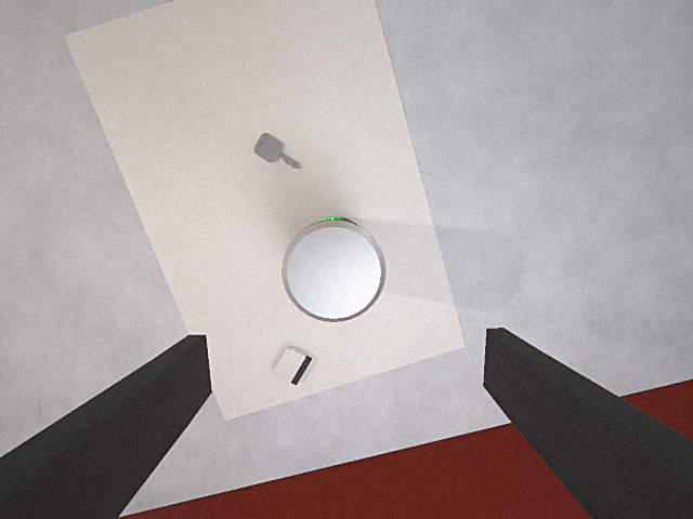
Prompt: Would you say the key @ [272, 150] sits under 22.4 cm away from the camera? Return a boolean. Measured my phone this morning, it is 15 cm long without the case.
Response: false

